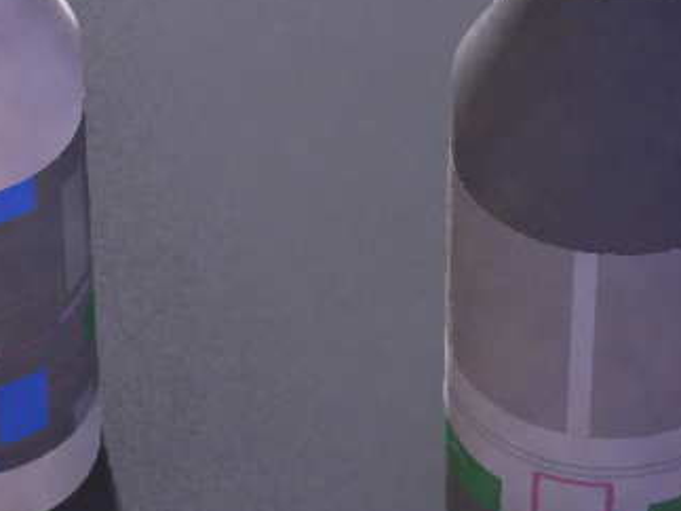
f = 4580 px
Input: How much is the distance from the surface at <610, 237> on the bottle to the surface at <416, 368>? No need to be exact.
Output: About 12 cm
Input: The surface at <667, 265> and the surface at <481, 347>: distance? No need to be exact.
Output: About 4 cm
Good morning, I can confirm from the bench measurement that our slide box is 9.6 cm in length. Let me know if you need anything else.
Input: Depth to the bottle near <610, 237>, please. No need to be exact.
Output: About 79 cm
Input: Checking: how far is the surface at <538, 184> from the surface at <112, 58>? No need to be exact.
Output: About 20 cm
